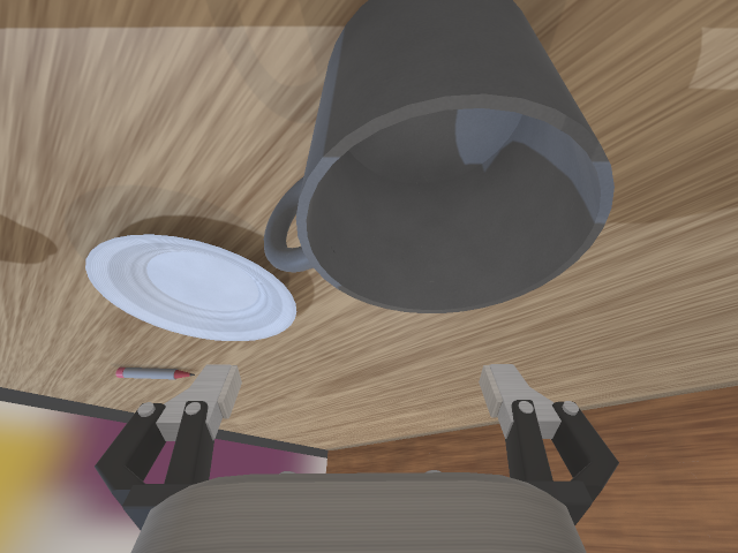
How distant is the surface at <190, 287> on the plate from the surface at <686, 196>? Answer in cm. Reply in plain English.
Between the surface at <190, 287> on the plate and the surface at <686, 196>, the distance is 33.3 centimeters.
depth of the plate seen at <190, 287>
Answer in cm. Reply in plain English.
The range from the camera to the plate seen at <190, 287> is 28 centimeters.
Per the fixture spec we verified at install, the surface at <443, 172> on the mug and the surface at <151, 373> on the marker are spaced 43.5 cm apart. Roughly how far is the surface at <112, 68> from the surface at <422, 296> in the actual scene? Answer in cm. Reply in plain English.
As the crow flies, the surface at <112, 68> to the surface at <422, 296> is 16.3 centimeters.
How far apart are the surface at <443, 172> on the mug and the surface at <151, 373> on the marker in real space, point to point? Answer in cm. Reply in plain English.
The direct distance between the surface at <443, 172> on the mug and the surface at <151, 373> on the marker works out to 43.5 centimeters.
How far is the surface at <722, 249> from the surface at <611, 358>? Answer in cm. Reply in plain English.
In the real scene, the surface at <722, 249> and the surface at <611, 358> are separated by 18.3 centimeters, point to point.
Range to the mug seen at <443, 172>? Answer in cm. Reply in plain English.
Measured from the camera, the mug seen at <443, 172> is 18.2 centimeters away.
